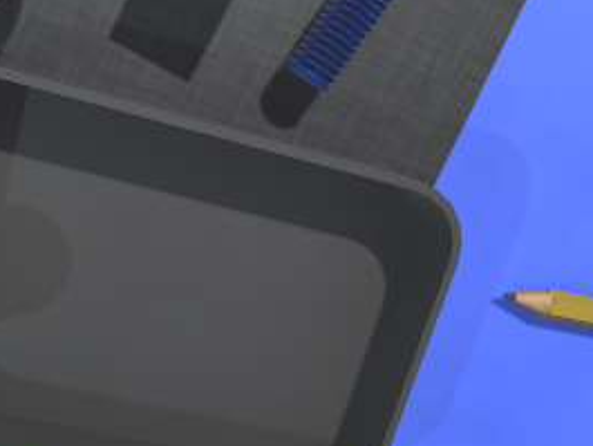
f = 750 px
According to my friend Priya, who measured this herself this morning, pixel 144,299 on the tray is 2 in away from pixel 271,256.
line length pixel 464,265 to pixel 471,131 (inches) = 2
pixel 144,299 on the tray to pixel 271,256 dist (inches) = 2
